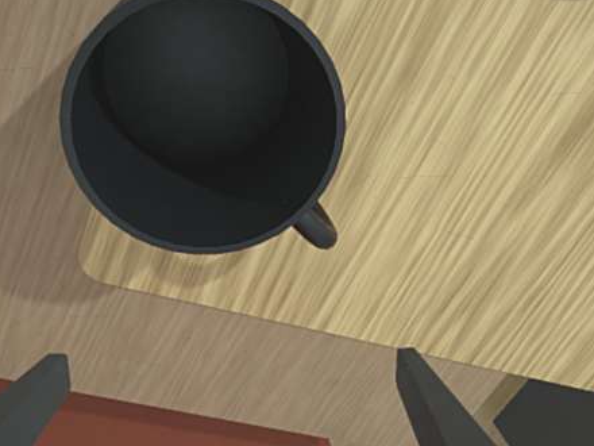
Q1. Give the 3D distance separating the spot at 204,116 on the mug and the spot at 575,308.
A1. The 3D distance between the spot at 204,116 on the mug and the spot at 575,308 comes to 292 mm.

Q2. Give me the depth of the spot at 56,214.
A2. Along the camera's viewing axis, the spot at 56,214 is 239 mm out.

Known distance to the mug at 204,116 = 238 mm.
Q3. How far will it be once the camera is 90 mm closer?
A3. That would be 148 mm.

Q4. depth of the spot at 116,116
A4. The spot at 116,116 sits 227 mm from the camera.

